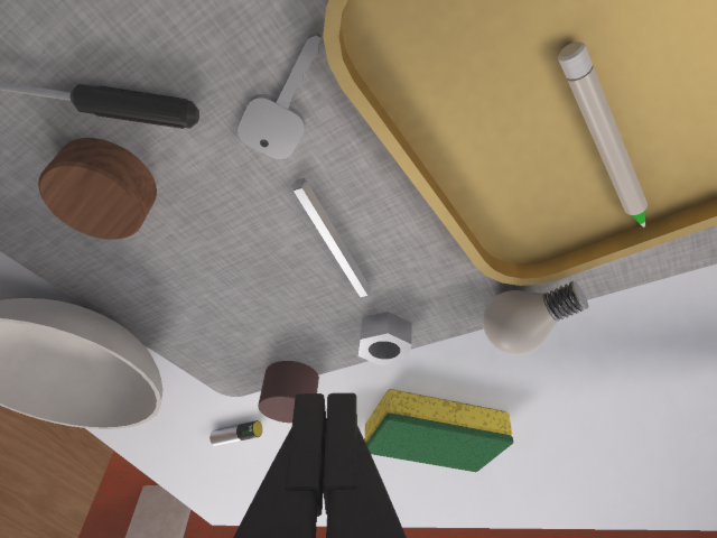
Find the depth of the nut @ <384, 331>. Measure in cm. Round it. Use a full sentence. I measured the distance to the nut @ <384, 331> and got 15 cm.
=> In camera coordinates, the nut @ <384, 331> has a depth of 15 cm.
